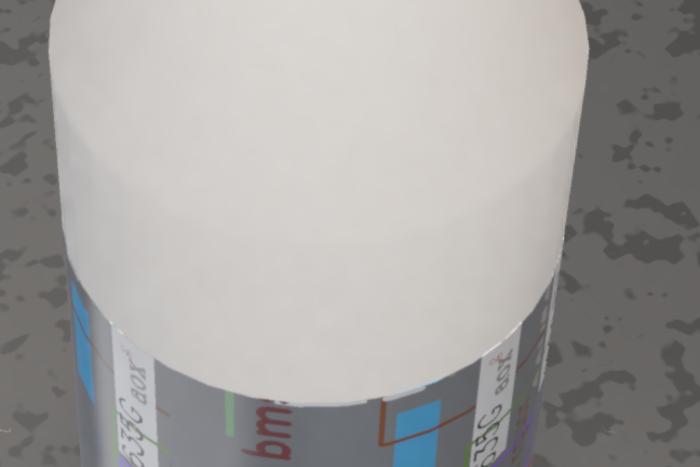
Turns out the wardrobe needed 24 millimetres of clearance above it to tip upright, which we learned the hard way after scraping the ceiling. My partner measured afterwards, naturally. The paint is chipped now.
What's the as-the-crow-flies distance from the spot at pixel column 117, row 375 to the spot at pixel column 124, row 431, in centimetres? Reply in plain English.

The spot at pixel column 117, row 375 and the spot at pixel column 124, row 431 are 1.3 centimeters apart.

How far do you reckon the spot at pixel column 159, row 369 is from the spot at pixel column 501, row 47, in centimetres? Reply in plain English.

The segment joining the spot at pixel column 159, row 369 and the spot at pixel column 501, row 47 has a length of 7.3 centimeters.

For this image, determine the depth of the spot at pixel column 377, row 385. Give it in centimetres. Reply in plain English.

The depth at the spot at pixel column 377, row 385 is 36.9 centimeters.

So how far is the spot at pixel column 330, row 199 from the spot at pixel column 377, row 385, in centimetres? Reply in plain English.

In the real scene, the spot at pixel column 330, row 199 and the spot at pixel column 377, row 385 are separated by 3.9 centimeters, point to point.

